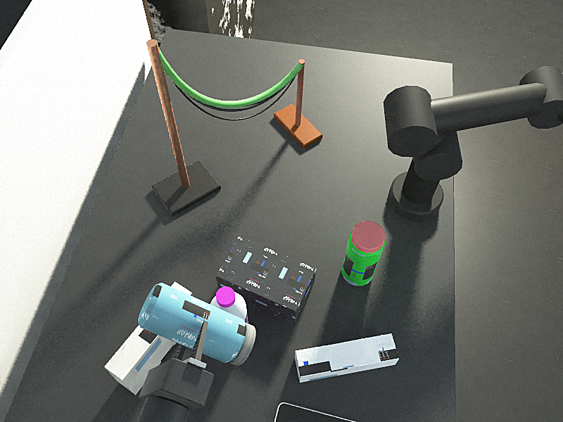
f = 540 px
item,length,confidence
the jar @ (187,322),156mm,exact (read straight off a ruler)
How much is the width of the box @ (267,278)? around 105mm
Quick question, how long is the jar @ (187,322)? 156mm
